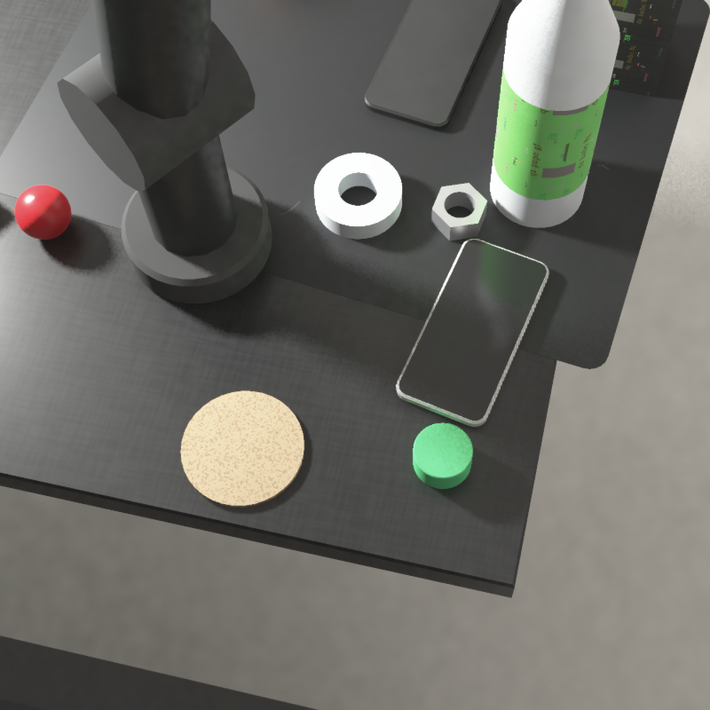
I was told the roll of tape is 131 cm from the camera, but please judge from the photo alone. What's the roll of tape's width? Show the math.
Depth ~ 95.1 cm
Edge pixels: (314, 195), (401, 195)
Size in the image = 401 - 314 = 87 px
Focal length ~ 1200 px
Actual size = depth * size in the image / focal length = 95.1 * 87 / 1200 = 6.9 cm
